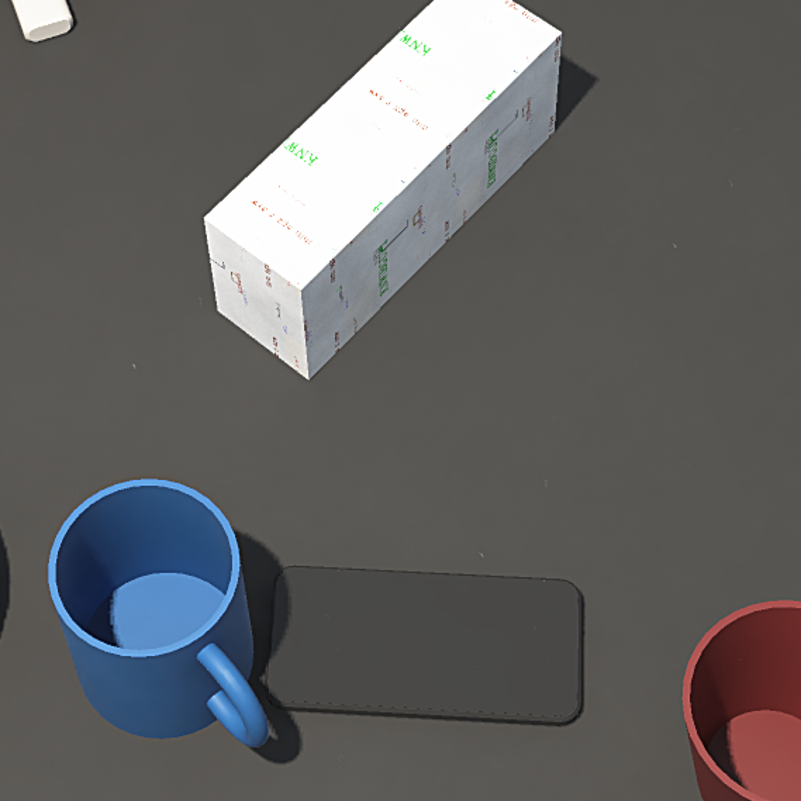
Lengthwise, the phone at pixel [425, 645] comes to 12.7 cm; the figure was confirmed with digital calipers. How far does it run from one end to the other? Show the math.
Physical size = 12.7 cm, as given
There's nothing to calculate: the length is 12.7 cm.
